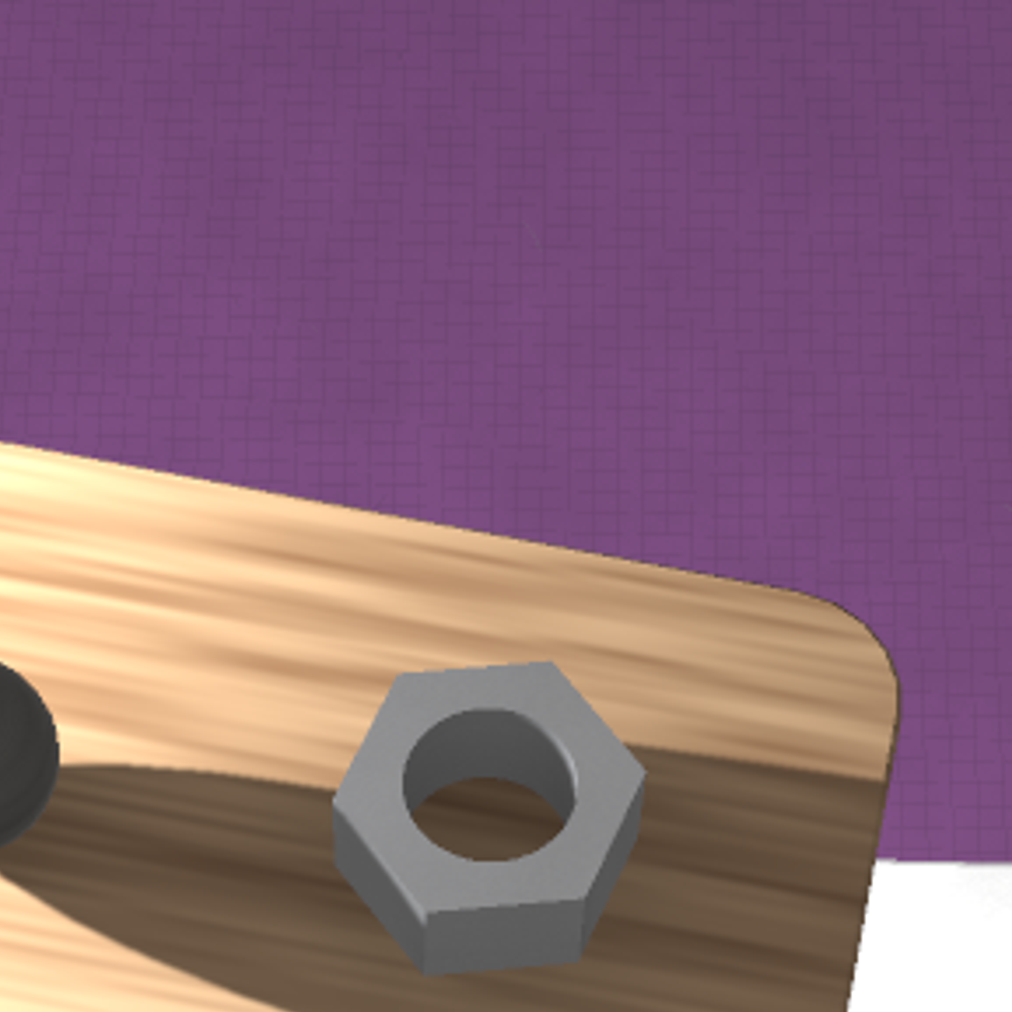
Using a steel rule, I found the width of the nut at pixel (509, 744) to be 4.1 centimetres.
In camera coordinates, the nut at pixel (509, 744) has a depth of 59.2 centimetres.
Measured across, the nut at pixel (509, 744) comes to 4.1 centimetres.
